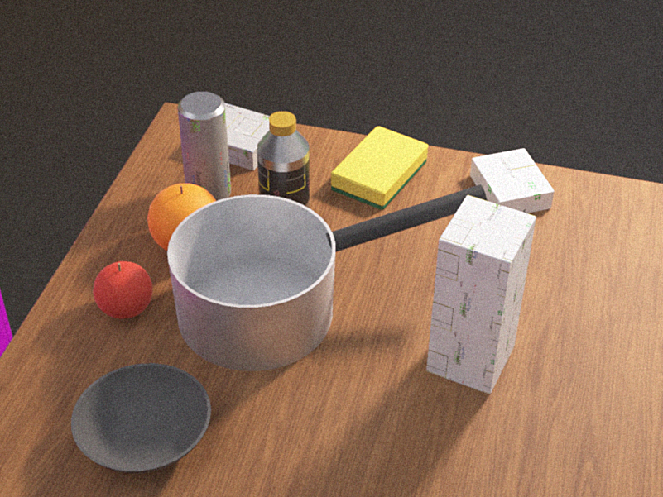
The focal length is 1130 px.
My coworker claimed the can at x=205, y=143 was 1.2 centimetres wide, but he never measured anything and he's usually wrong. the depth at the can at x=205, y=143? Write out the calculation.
Actual span ≈ 5.1 cm
Edges: (181, 148), (226, 145)
Span in pixels = √((226 − 181)² + (148 − 145)²) = 45 px
Depth = focal length × actual span / span in pixels = 1130 × 5.1 / 45 = 128.1 cm
